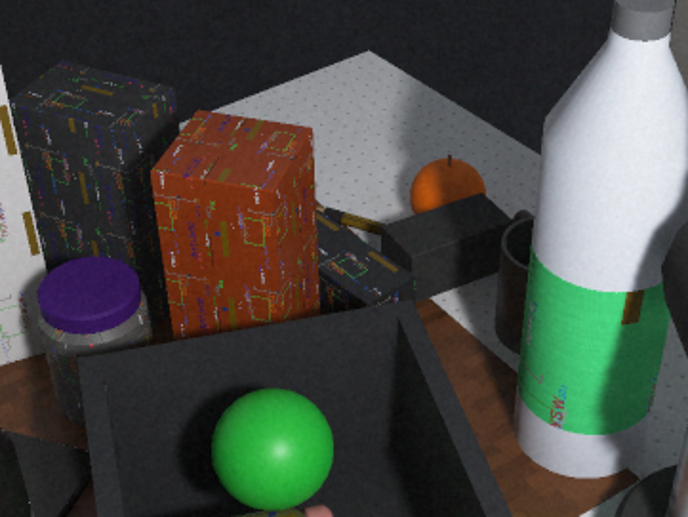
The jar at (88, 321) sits 75.7 cm from the camera.
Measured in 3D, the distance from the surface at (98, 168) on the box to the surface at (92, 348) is 13 cm.
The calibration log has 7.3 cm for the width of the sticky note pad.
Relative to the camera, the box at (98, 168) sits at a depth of 82.5 cm.
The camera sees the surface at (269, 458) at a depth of 63 cm.
